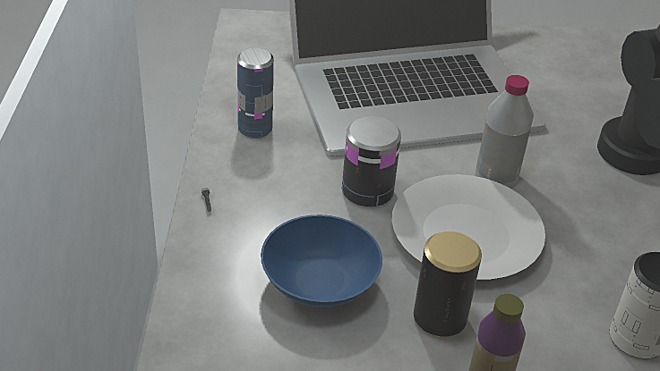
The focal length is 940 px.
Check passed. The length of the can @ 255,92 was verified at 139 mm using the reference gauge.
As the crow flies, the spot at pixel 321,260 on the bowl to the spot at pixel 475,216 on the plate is 233 mm.
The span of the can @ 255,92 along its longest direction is 139 mm.
